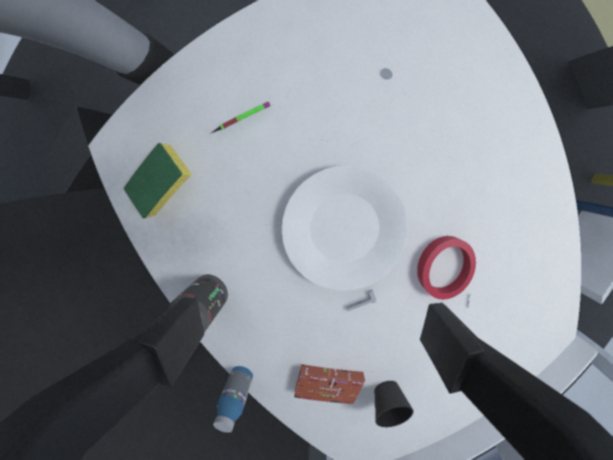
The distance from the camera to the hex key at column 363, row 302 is 14 in.
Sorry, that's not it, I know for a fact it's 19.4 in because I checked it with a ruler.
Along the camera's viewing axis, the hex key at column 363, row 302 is 19.4 in out.
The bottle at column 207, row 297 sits 16.8 in from the camera.
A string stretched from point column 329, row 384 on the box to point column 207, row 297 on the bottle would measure 14.2 in.
